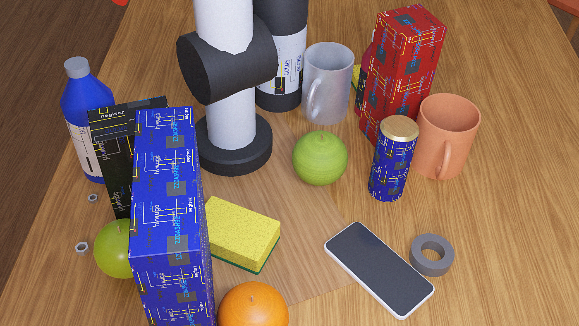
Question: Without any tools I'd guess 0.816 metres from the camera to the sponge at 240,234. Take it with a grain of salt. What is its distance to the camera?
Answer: approx. 0.731 metres

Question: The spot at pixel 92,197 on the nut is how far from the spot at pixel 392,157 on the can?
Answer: approx. 0.437 metres

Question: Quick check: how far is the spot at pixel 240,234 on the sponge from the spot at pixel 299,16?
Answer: approx. 0.339 metres

